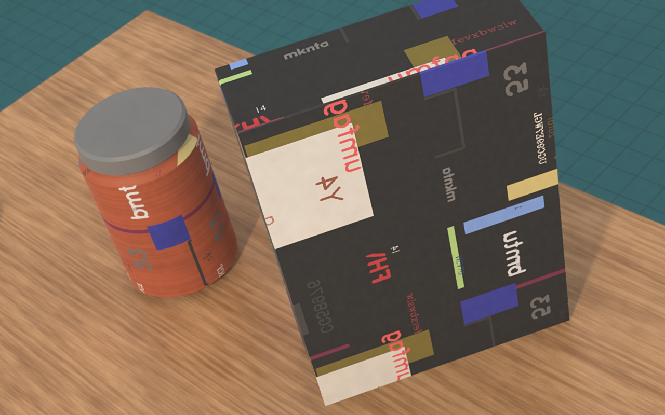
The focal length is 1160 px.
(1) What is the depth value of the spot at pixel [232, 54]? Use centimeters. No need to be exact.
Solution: 100
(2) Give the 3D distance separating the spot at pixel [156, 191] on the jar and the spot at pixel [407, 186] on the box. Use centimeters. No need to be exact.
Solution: 19
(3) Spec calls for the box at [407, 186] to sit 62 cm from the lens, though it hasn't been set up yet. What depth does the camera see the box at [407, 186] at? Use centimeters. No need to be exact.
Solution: 61
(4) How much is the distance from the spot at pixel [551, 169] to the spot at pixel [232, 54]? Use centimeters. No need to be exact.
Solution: 44
